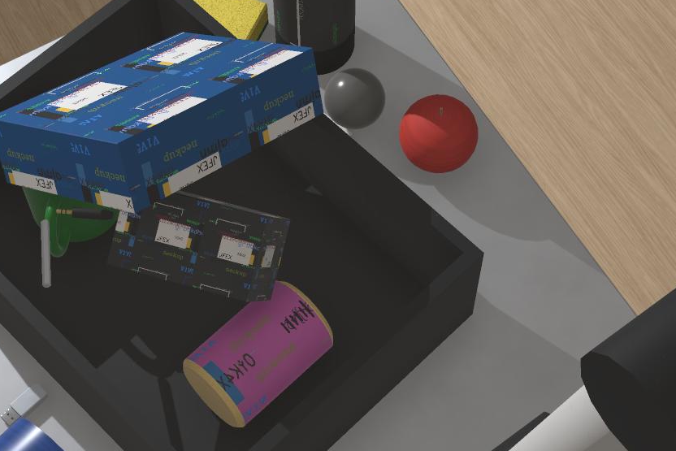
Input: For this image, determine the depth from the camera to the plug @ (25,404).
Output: About 129.4 cm.
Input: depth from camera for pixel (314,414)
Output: It's roughly 118.2 cm from the lens.
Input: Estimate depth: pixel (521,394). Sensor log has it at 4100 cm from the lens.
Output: I think there's been a mix-up: it looks like 130.8 cm, not 4100 cm.
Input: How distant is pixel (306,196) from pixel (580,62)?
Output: About 91.4 cm apart.
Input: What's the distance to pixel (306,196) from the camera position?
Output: Depth: 139.3 cm.
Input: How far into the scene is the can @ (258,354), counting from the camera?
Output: Its depth is about 124.3 cm.
